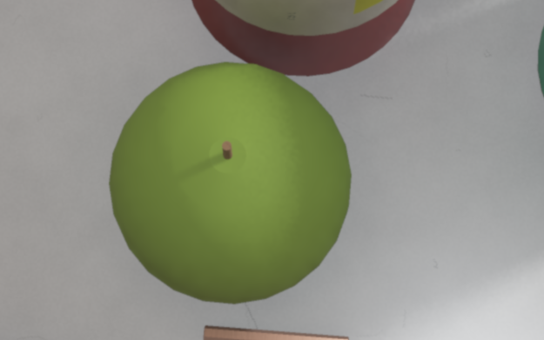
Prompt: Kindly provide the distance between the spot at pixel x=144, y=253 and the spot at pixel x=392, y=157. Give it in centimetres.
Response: 9.3 centimetres

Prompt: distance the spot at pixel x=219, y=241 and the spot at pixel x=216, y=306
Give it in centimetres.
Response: 5.9 centimetres

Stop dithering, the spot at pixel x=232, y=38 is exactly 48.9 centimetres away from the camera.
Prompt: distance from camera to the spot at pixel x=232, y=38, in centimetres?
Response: 48.9 centimetres

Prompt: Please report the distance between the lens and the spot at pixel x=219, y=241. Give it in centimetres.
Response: 42.8 centimetres

